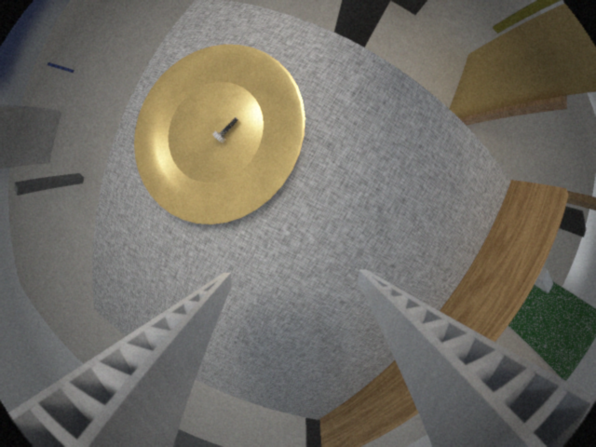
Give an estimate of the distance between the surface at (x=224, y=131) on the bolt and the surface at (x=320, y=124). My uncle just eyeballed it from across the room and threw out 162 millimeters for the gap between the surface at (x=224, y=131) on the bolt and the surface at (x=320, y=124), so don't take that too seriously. It's about 127 millimeters.
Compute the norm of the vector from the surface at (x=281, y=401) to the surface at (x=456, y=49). Somewhere around 2152 millimeters.
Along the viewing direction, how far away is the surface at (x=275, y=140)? 261 millimeters, roughly.
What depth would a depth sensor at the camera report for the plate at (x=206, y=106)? It's about 254 millimeters away.
